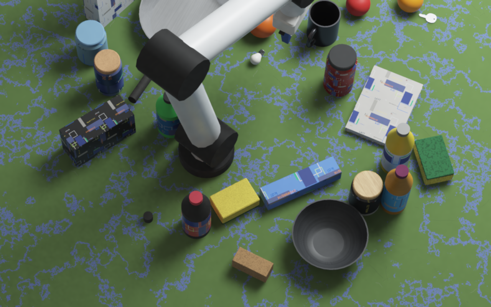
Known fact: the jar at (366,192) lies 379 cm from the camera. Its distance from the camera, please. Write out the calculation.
Distance from the camera ≈ 379.0 cm, as given
Answer: 379.0 cm
